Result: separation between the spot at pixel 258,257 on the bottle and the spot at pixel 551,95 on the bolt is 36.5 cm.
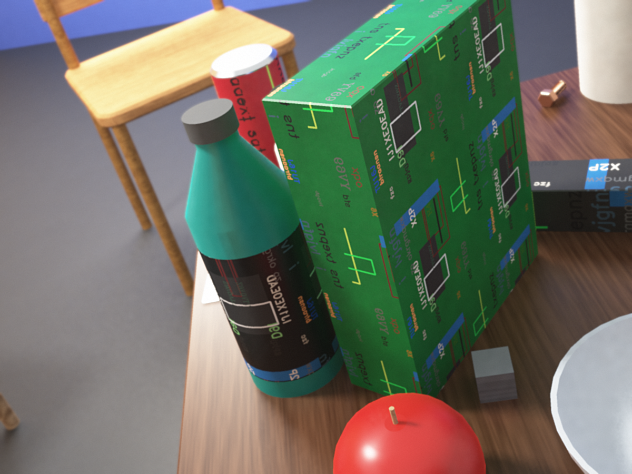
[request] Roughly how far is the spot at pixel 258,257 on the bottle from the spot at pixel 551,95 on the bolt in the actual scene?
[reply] 36.5 cm.
